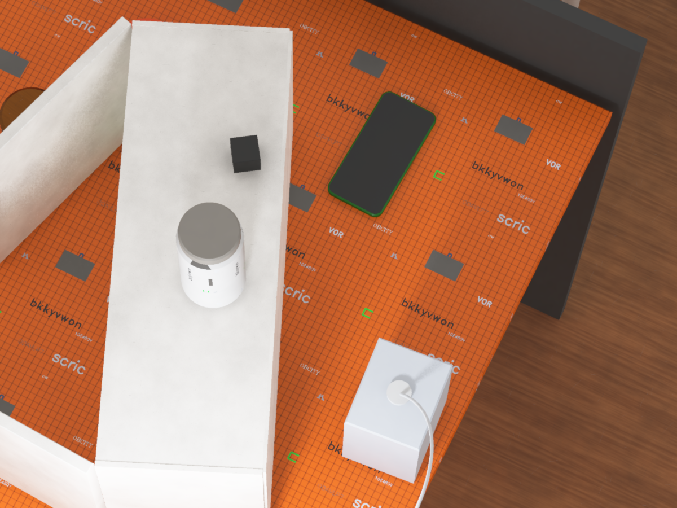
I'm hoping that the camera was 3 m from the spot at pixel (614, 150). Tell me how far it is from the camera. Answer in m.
~3.99 m.
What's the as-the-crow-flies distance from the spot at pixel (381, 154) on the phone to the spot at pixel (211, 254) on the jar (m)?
~0.54 m.
